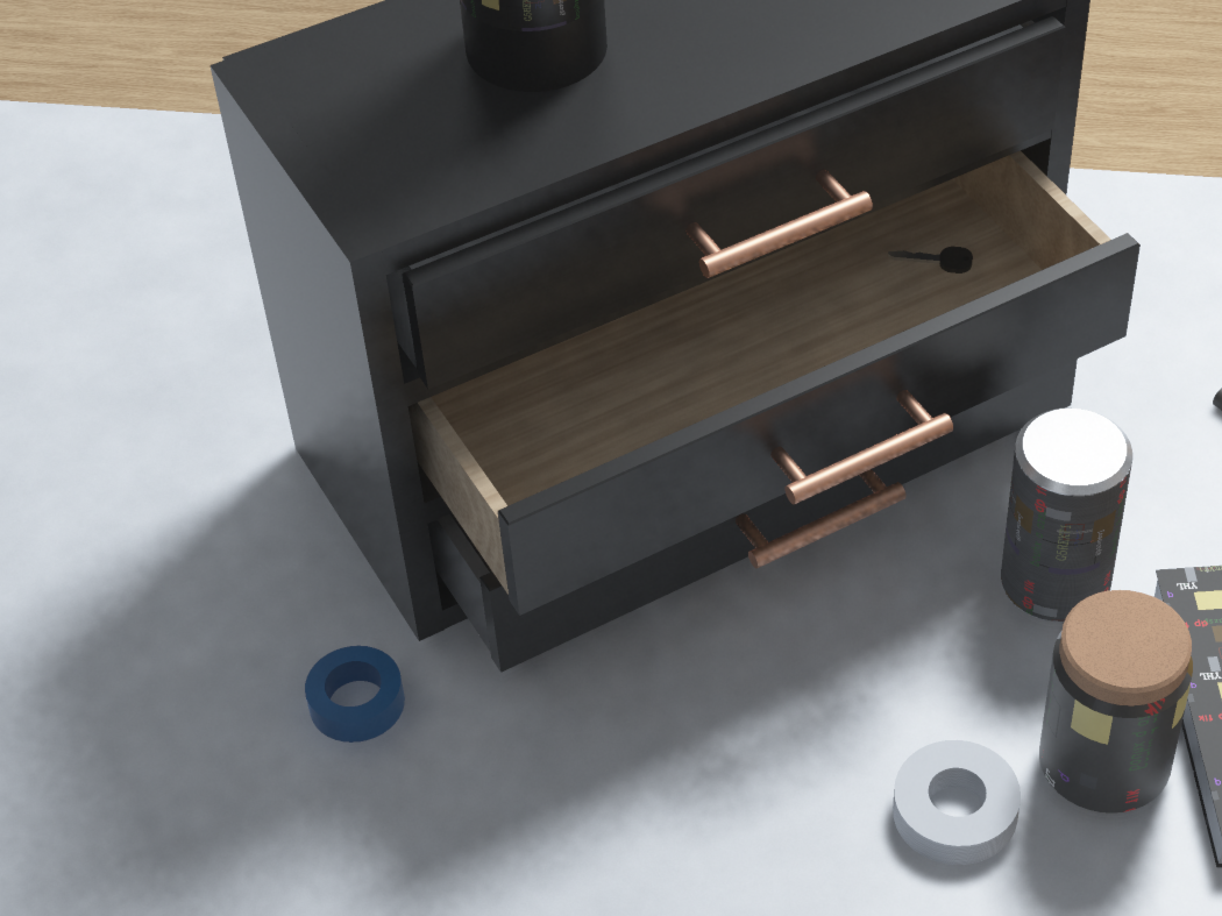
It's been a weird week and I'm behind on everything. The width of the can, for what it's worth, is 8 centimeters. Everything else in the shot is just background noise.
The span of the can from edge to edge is 8 centimeters.
